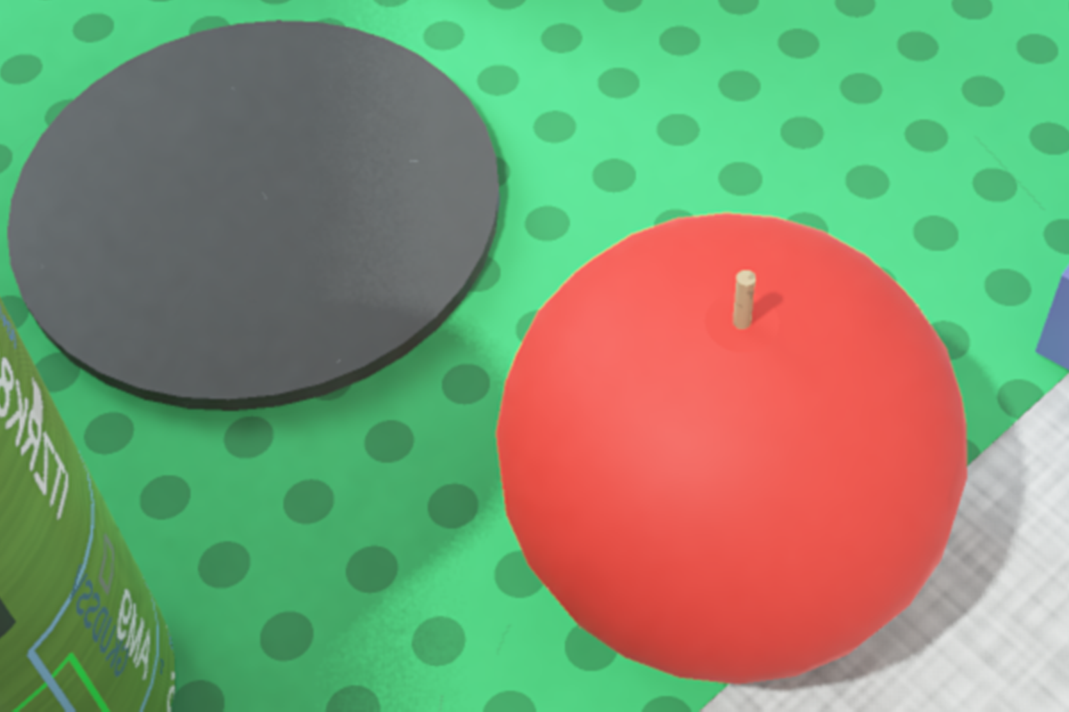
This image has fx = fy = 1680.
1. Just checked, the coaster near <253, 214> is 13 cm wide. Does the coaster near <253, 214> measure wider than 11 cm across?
yes
